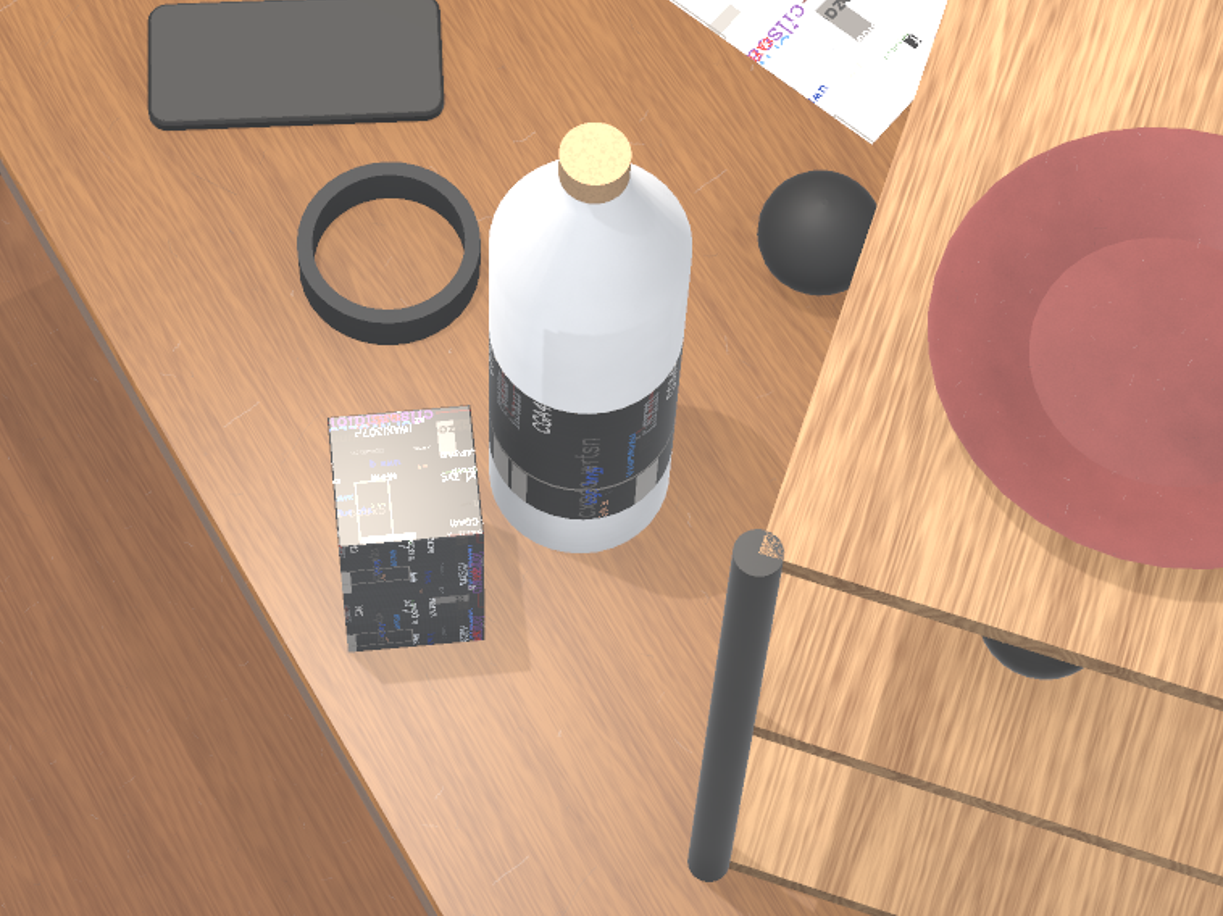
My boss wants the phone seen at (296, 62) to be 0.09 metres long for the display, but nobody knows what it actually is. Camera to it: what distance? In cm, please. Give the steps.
Actual size ≈ 15.0 cm
Edges: (148, 68), (440, 56)
Size in pixels = √((440 − 148)² + (68 − 56)²) = 292 px
Focal length ≈ 3670 px
Distance = focal length × actual size ÷ size in pixels = 3670 × 15.0 ÷ 292 = 188.5 cm
